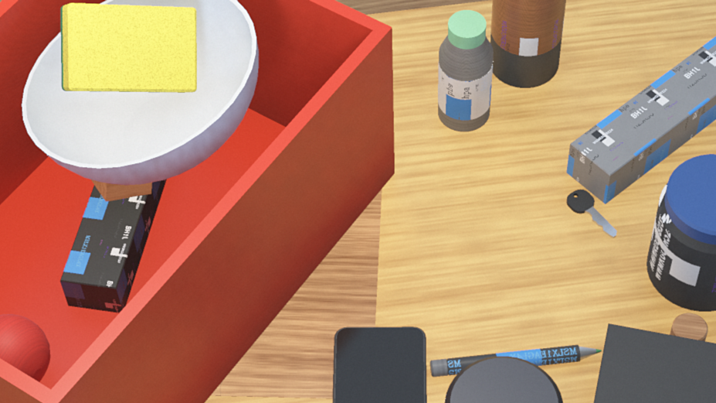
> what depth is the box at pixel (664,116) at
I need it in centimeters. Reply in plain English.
124.3 cm or so.
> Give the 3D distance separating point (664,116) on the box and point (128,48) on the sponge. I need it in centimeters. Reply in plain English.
It's about 42.9 cm.
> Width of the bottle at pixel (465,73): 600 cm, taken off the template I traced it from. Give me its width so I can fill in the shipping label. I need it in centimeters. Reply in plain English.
I think there's been a mix-up: it looks like 4.2 cm, not 600 cm.
